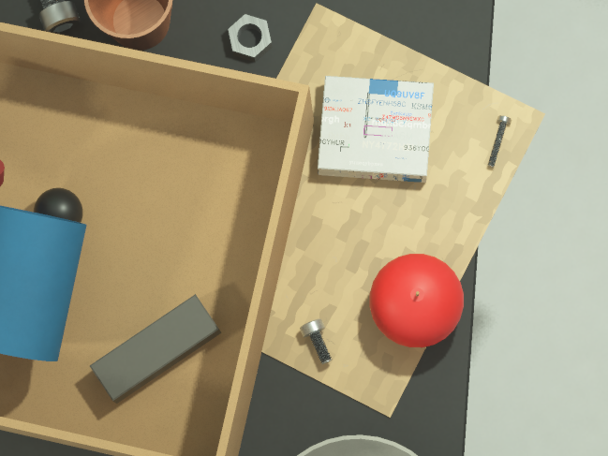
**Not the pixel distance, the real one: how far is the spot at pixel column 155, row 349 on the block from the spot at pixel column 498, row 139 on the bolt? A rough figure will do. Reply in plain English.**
As the crow flies, the spot at pixel column 155, row 349 on the block to the spot at pixel column 498, row 139 on the bolt is 1 foot.

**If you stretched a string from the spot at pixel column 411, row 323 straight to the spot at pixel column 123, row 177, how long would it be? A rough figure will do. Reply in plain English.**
The straight-line distance between the spot at pixel column 411, row 323 and the spot at pixel column 123, row 177 is 1 foot.

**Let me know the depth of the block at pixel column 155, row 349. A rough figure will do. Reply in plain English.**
The depth of the block at pixel column 155, row 349 is 5 feet.

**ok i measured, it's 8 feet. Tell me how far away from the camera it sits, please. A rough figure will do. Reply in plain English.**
Along the camera's viewing axis, the block at pixel column 155, row 349 is 8 feet out.

